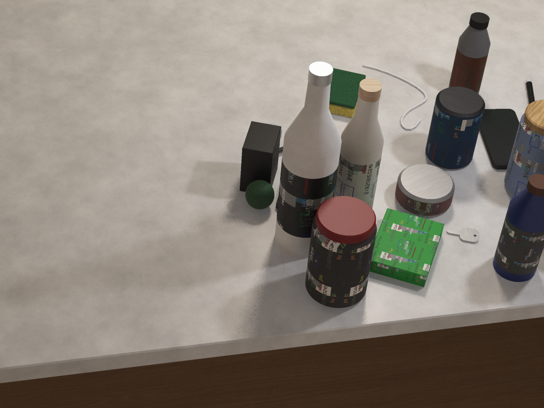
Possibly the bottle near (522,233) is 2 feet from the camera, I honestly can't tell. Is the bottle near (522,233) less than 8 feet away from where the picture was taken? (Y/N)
Y
